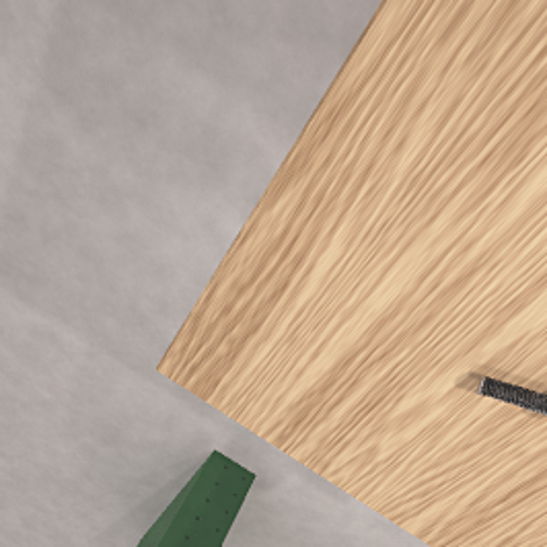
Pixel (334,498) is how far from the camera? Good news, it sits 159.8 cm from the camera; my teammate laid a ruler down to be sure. 159.8 cm
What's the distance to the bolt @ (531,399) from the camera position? 31.4 cm
